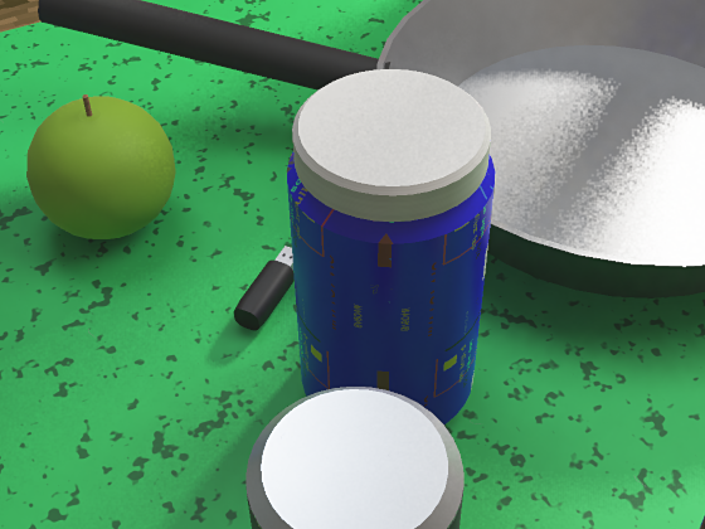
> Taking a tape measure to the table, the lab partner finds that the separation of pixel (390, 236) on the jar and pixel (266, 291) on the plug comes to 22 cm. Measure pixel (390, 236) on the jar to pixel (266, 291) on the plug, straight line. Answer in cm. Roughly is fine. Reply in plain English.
Straight-line distance, pixel (390, 236) on the jar to pixel (266, 291) on the plug: 22 cm.
